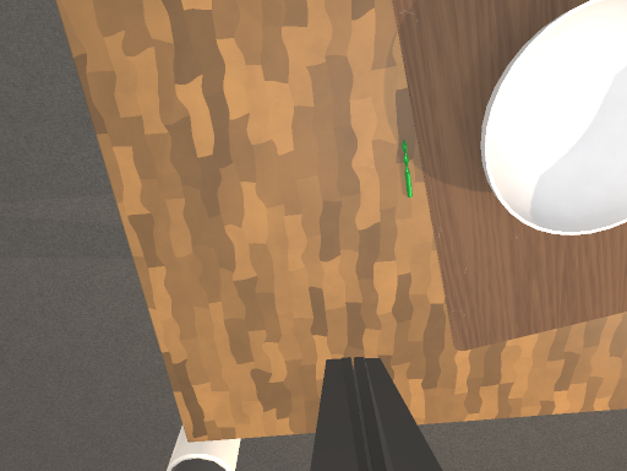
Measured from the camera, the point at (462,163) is 36.1 centimetres away.
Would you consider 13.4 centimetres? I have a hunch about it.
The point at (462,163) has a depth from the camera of 36.1 centimetres.
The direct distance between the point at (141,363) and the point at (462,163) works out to 135.8 centimetres.
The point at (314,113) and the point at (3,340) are 151.7 centimetres apart.
